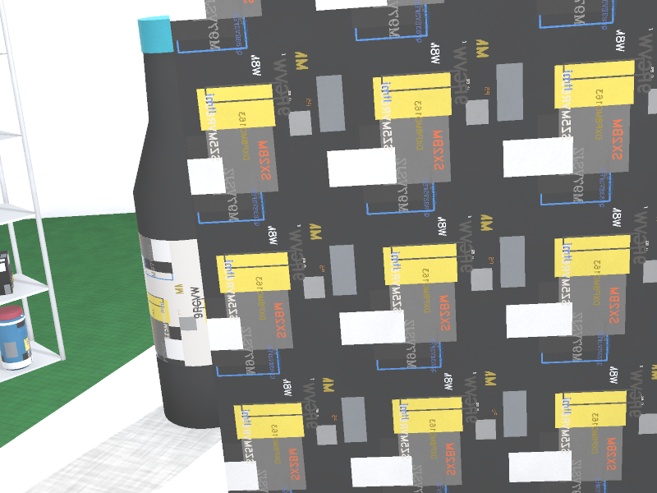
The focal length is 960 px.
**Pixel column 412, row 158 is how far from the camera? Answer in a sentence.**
It's about 34.6cm away.

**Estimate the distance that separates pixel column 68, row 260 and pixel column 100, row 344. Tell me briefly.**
Looks like 78.9cm.

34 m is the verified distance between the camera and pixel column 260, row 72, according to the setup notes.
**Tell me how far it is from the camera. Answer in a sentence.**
It looks closer to 34cm, so I'd double-check that 34 m.

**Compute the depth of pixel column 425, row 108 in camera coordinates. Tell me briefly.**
About 34cm.

